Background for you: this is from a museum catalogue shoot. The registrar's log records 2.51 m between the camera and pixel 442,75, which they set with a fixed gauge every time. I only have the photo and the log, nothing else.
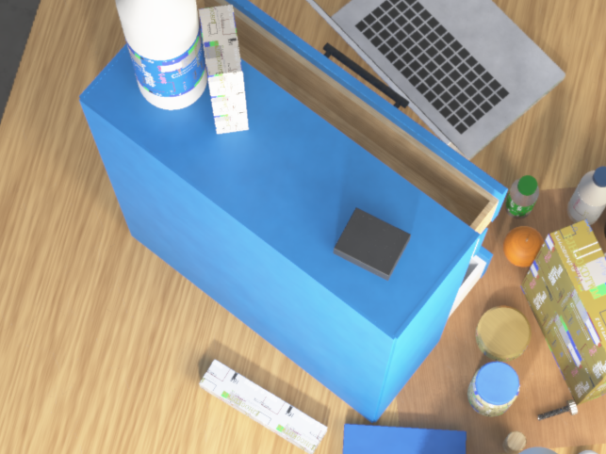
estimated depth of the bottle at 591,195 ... 2.32 m.
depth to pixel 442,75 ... 2.51 m.
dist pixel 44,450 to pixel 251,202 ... 0.72 m.
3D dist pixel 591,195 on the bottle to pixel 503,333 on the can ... 0.26 m.
